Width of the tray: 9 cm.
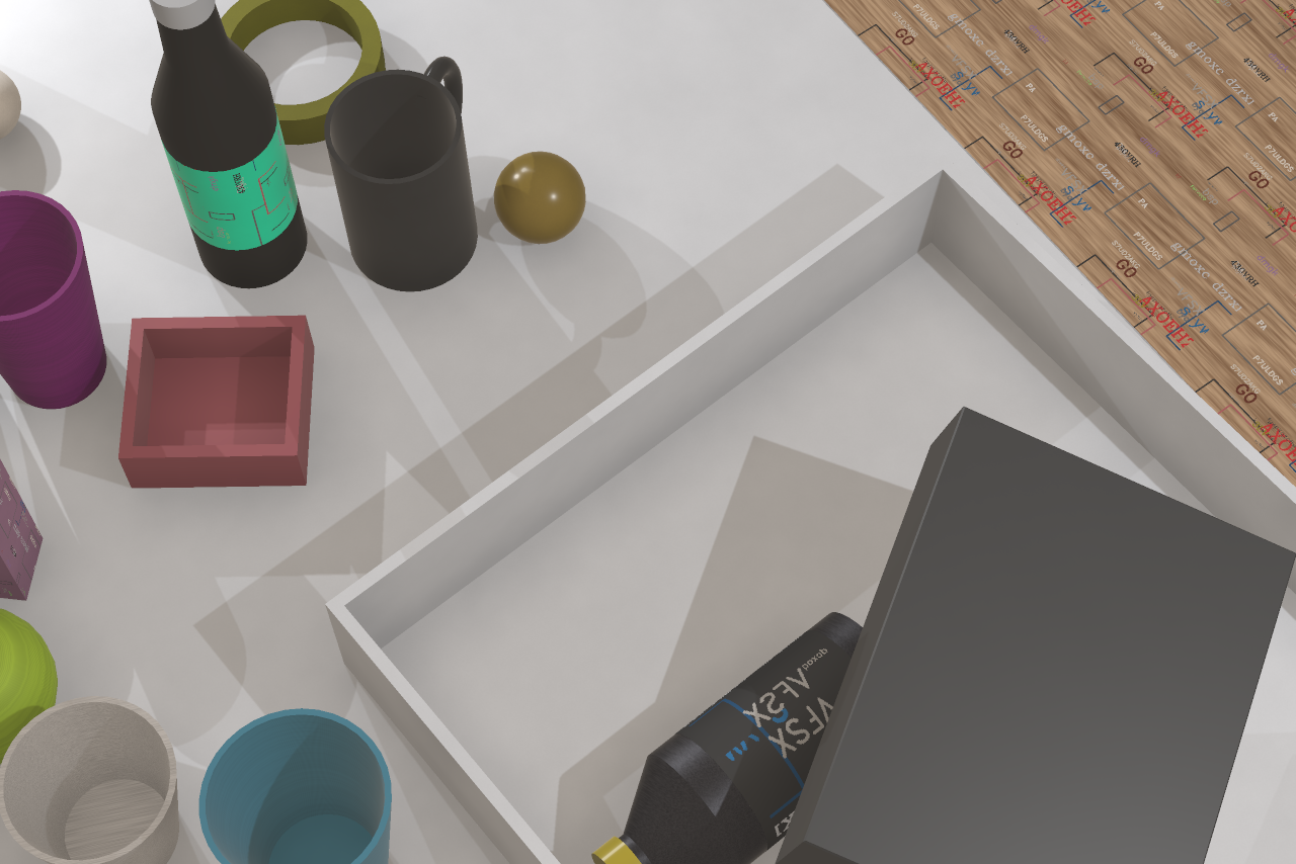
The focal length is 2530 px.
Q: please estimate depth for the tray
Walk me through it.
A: Real size = 9.0 cm (from the question)
Opposite edges: (124, 403), (311, 400)
Size in the image = √((311 - 124)² + (403 - 400)²) = 187 px
Depth = focal length · real size / size in the image = 2530 · 9.0 / 187 = 121.8 cm
